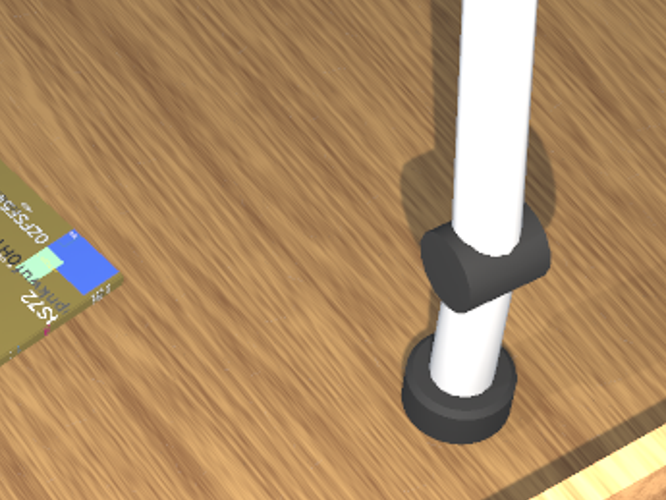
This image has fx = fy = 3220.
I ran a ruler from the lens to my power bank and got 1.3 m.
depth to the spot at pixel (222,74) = 2.2 m
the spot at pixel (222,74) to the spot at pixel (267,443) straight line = 0.3 m
